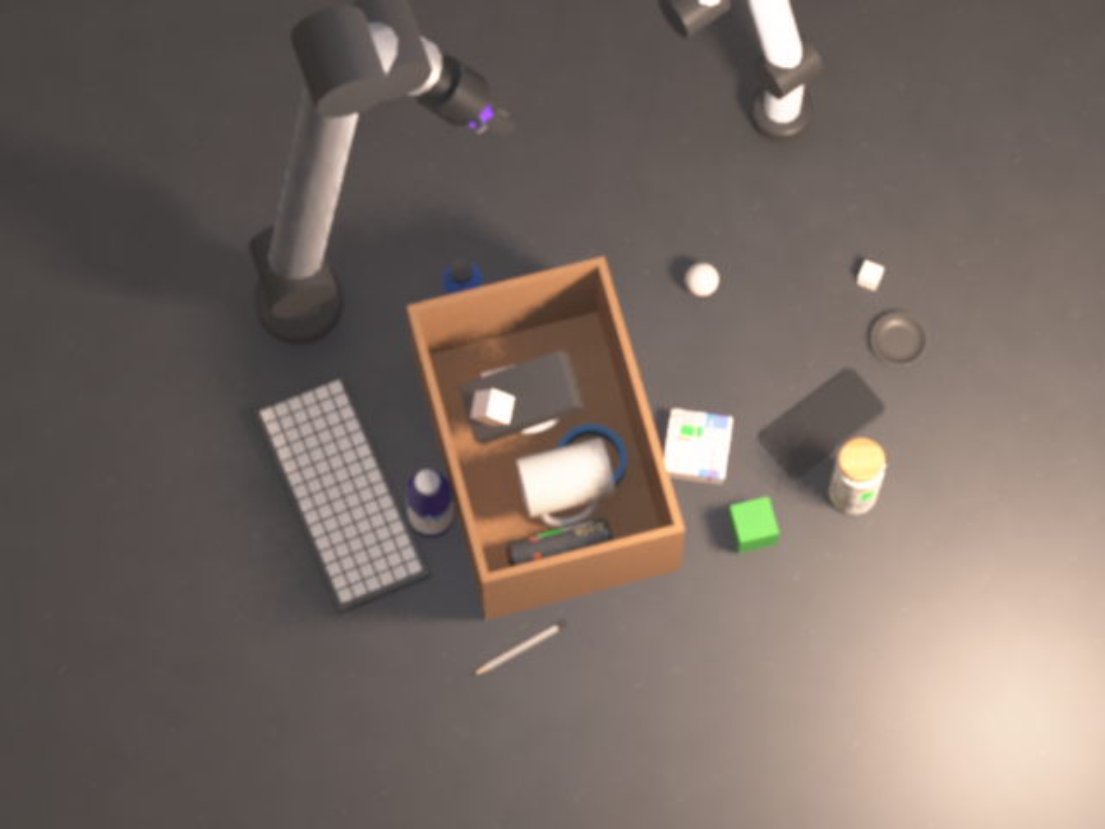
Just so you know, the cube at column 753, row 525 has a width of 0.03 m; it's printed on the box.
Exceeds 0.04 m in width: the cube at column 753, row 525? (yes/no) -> No
